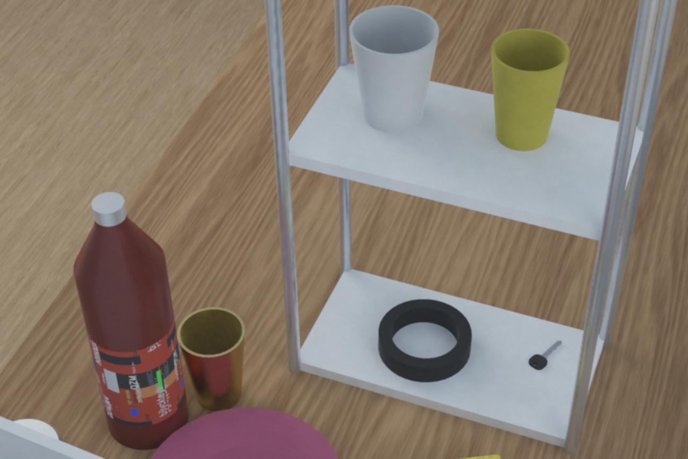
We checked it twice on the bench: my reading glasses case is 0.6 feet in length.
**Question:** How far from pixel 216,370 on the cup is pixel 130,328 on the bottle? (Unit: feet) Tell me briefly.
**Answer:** Close to 0.5 feet.

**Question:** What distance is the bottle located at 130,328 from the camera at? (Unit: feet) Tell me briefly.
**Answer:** 3.9 feet or so.

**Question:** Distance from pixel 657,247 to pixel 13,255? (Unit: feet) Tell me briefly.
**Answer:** That's roughly 5.2 feet.

